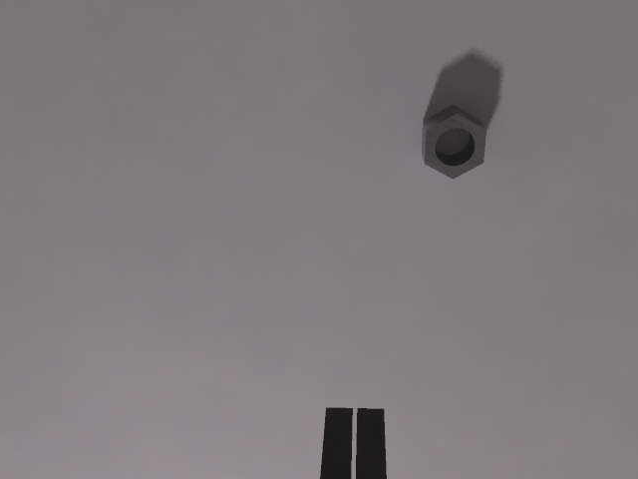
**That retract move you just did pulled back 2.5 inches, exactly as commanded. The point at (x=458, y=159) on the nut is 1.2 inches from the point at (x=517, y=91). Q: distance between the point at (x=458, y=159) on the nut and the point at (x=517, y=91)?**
Straight line: 1.2 inches.

